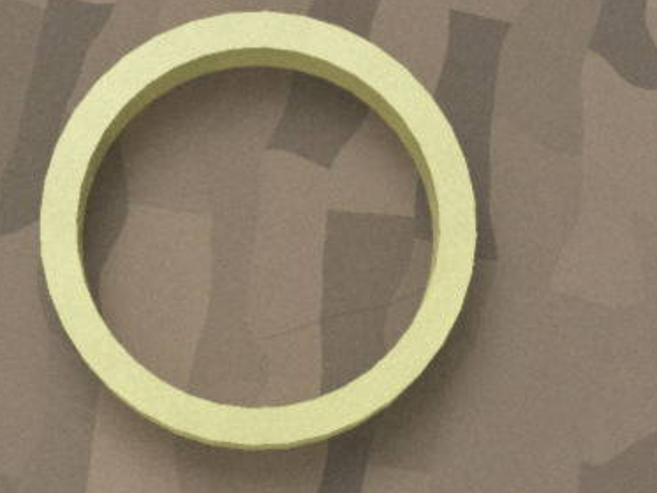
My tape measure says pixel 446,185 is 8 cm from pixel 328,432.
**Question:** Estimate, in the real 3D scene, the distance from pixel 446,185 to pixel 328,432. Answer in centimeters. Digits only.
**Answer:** 8

